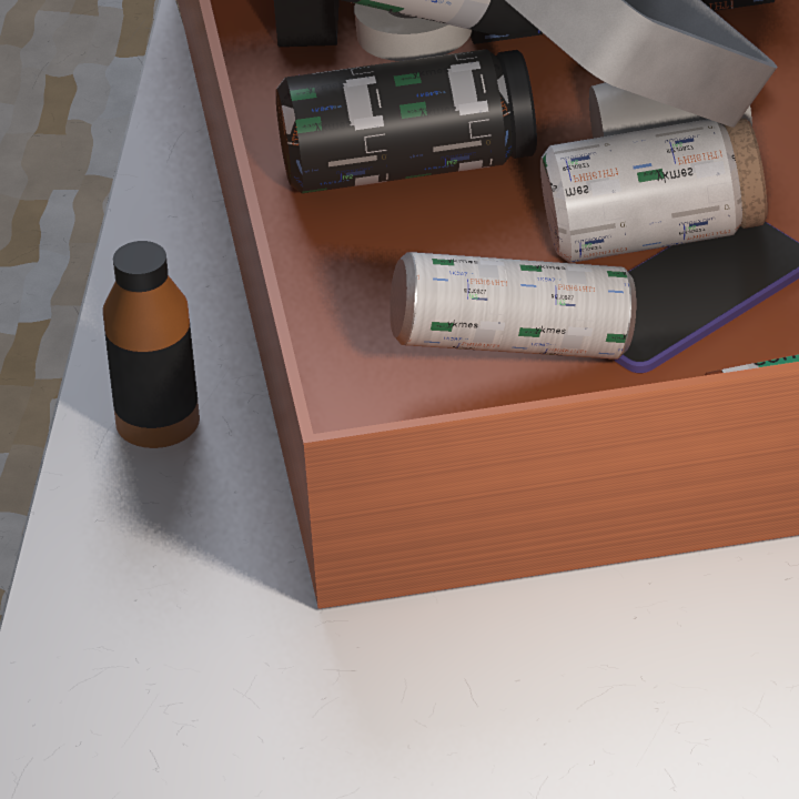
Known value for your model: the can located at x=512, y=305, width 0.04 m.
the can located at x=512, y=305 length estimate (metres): 0.11
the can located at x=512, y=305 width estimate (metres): 0.04
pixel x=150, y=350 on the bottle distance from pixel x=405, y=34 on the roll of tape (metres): 0.24
